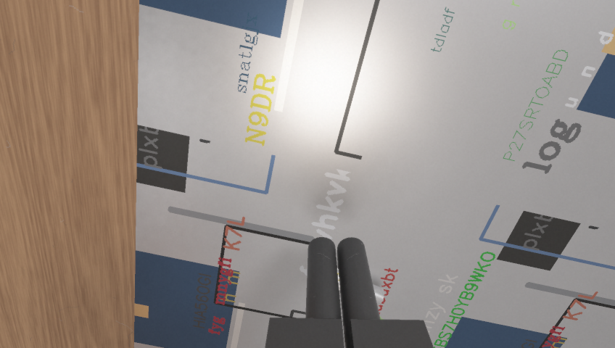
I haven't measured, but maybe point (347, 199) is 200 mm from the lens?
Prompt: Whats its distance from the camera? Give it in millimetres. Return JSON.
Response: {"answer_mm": 168}

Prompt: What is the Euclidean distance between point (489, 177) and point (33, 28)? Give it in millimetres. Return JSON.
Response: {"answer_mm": 222}

